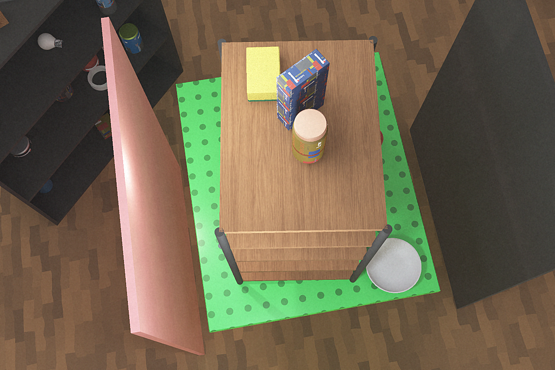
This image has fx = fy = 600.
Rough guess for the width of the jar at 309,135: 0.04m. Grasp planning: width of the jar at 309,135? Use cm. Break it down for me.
Depth ≈ 107.9 cm
Edges: (292, 133), (326, 138)
Span in the image = √((326 − 292)² + (138 − 133)²) = 34 px
Actual span = depth × span in the image ÷ focal length = 107.9 × 34 ÷ 600 = 6.1 cm
